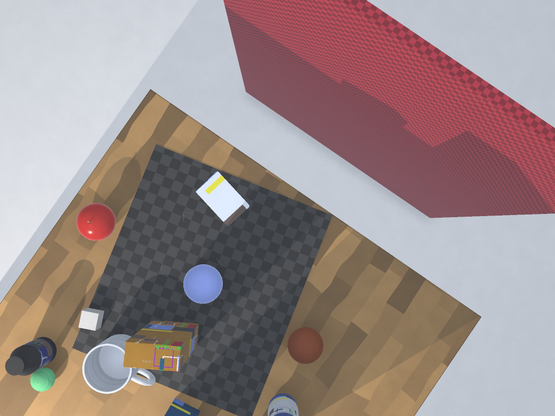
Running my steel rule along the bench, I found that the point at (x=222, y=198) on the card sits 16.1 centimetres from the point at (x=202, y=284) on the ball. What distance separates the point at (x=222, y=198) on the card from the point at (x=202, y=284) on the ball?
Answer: 16.1 centimetres
